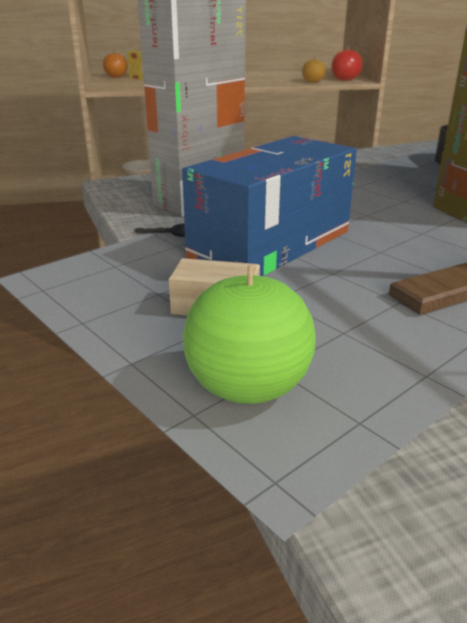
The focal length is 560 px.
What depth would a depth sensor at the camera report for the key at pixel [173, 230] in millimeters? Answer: The distance from the camera to the key at pixel [173, 230] is 473 mm.
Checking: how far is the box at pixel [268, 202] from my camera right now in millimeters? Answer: The range from the camera to the box at pixel [268, 202] is 381 mm.
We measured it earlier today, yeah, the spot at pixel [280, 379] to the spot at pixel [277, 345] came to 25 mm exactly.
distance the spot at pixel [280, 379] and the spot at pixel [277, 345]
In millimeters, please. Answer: The 3D distance between the spot at pixel [280, 379] and the spot at pixel [277, 345] comes to 25 mm.
